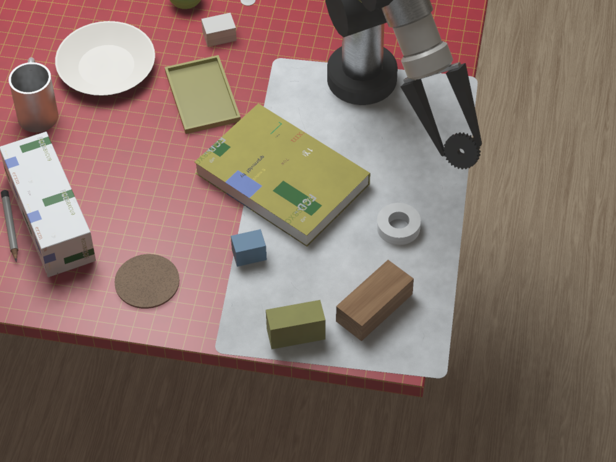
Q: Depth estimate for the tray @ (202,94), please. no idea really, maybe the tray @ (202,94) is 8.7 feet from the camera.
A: 8.9 feet
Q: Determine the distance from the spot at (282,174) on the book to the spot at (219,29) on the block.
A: 1.1 feet
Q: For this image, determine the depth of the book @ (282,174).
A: 8.5 feet
